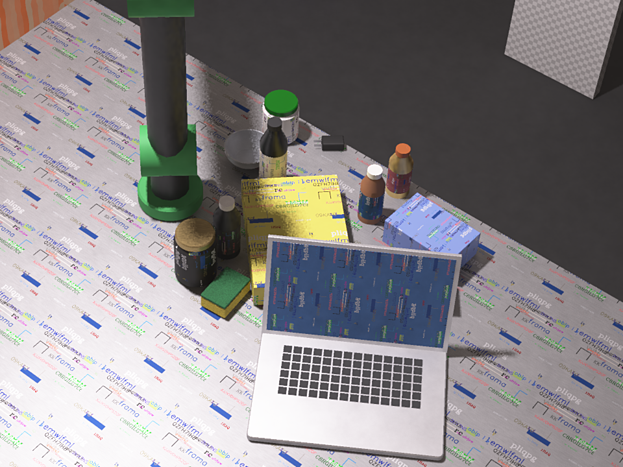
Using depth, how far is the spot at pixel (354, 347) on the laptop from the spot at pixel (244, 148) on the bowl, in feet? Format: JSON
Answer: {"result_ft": 1.9}
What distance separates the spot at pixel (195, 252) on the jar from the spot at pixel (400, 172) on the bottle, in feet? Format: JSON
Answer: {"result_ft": 1.6}
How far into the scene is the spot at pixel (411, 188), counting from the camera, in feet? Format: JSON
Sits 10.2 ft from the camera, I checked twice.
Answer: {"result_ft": 10.2}
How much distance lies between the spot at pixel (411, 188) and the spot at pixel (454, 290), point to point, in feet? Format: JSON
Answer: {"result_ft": 1.5}
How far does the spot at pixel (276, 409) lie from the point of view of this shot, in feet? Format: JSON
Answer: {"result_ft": 8.8}
